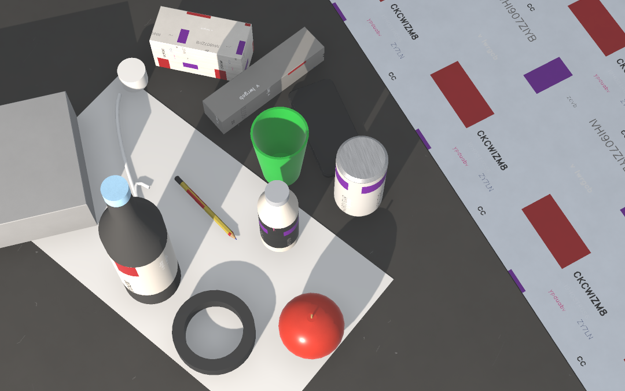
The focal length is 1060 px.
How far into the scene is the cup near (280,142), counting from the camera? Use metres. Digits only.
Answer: 1.45
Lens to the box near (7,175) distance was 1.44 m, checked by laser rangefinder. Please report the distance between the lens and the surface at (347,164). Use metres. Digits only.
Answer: 1.4
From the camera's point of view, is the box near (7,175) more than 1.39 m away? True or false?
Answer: True
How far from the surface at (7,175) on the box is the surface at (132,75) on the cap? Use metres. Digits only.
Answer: 0.24
